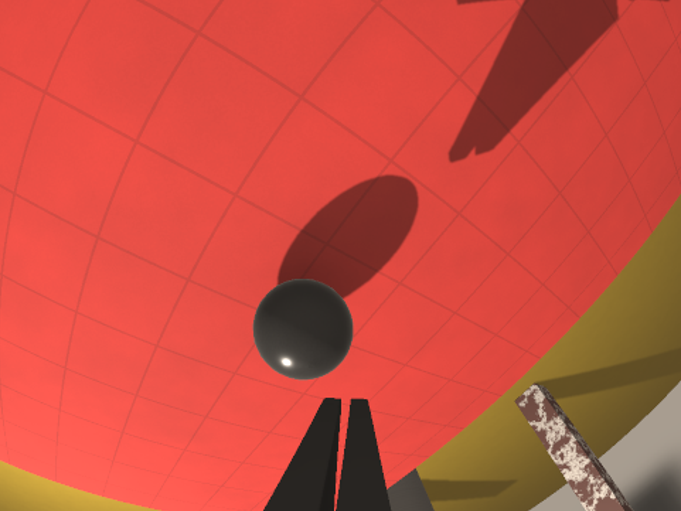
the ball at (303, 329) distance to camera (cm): 12.7
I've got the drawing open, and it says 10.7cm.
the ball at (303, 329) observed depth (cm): 10.7
